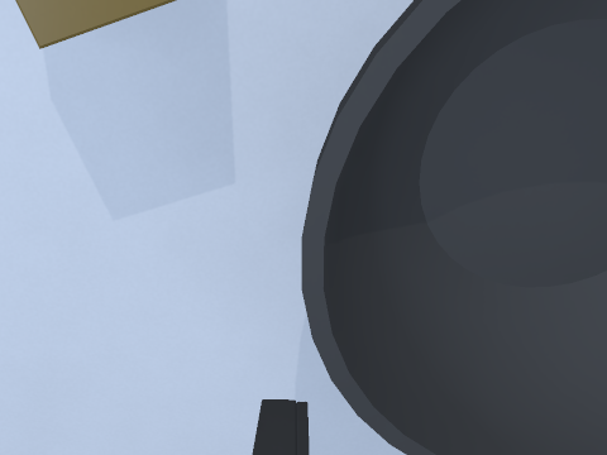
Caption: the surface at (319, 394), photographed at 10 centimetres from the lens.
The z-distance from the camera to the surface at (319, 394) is 10 centimetres.
